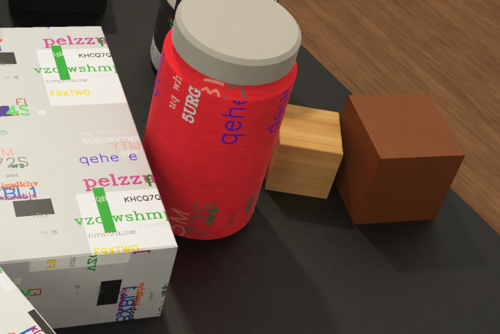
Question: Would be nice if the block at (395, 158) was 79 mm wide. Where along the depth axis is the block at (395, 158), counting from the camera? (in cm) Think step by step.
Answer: Real size: about 6.5 cm
Edge pixels: (341, 159), (464, 157)
Size in pixels = sqrt((464 - 341)^2 + (159 - 157)^2) = 123 px
Focal length: about 1080 px
Depth = focal length * real size / size in pixels = 1080 * 6.5 / 123 = 57.1 cm
